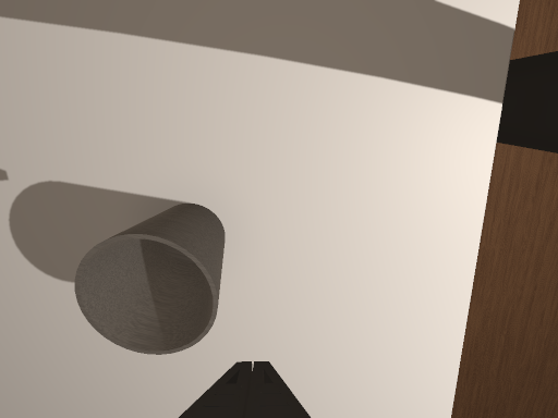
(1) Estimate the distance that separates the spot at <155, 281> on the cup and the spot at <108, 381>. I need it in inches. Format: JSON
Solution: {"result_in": 7.4}
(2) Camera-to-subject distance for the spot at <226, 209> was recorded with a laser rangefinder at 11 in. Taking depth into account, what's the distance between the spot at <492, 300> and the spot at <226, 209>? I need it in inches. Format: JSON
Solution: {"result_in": 63.2}
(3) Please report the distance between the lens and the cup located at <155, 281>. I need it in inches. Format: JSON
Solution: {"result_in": 10.2}
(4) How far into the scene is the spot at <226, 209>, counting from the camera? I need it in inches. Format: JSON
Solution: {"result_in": 11}
